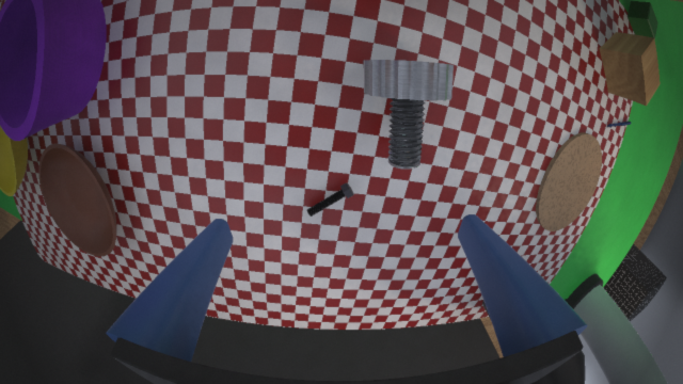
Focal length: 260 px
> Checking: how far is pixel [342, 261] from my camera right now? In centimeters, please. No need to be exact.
approx. 17 cm
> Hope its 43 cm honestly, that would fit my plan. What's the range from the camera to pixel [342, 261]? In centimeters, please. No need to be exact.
approx. 17 cm
